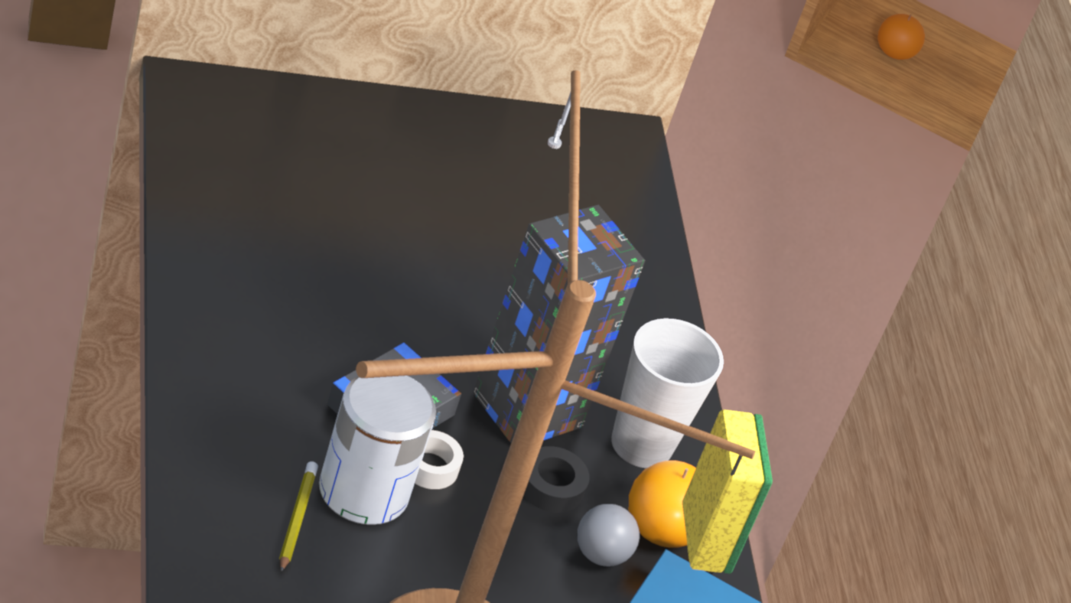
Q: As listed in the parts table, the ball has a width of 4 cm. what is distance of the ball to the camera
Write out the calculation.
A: Physical size ≈ 4.0 cm, as given
Endpoints: (577, 535), (639, 535)
Size in pixels = 639 - 577 = 62 px
Focal length ≈ 2690 px
Depth = focal length × physical size / size in pixels = 2690 × 4.0 / 62 = 173.5 cm
